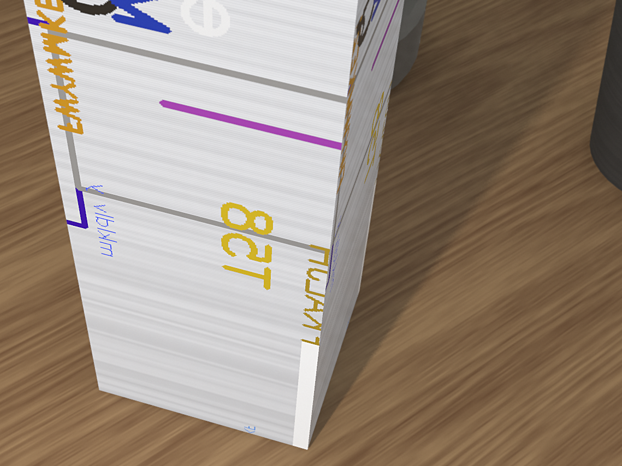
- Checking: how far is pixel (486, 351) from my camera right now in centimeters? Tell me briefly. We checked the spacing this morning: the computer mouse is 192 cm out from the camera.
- About 35.9 cm.
